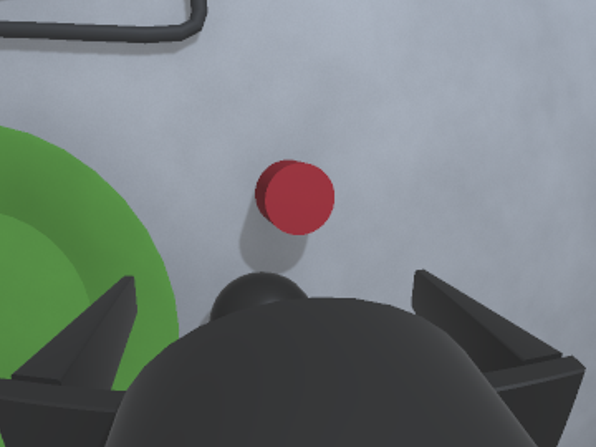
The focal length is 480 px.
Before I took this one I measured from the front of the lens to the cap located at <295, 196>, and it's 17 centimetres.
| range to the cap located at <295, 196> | 17 centimetres. |
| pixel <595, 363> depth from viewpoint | 28 centimetres. |
